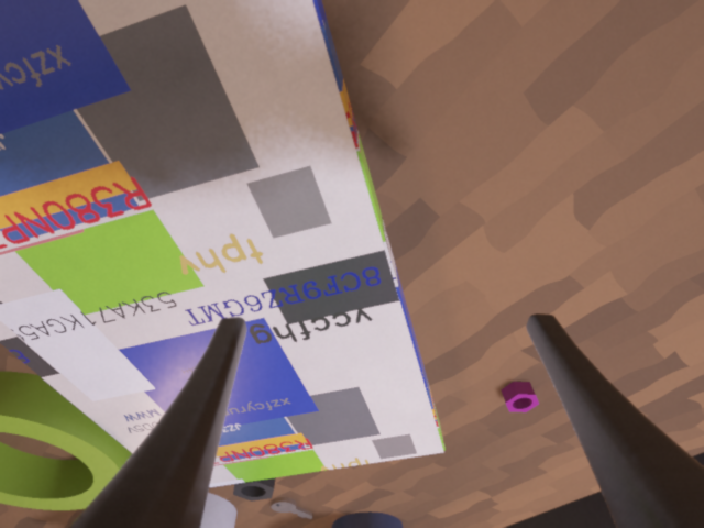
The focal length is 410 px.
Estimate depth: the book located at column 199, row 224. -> Roughly 138 mm.
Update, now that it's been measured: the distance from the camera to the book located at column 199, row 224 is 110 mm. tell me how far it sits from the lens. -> 110 mm.
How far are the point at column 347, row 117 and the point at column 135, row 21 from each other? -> Roughly 46 mm.
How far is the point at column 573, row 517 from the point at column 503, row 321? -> Roughly 439 mm.
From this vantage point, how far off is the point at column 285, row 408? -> Roughly 162 mm.
